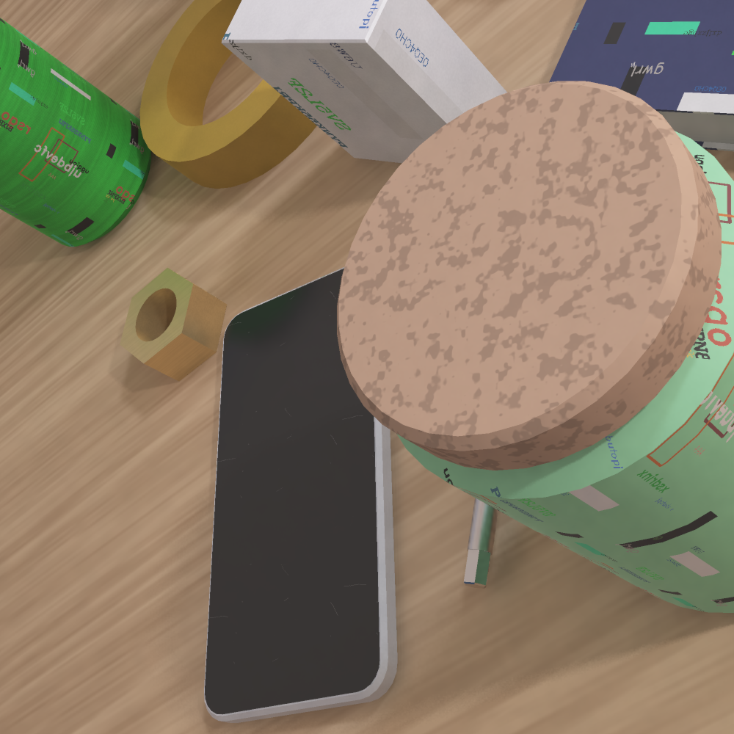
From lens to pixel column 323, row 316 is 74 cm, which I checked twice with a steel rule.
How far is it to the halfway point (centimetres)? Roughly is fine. 37 cm.
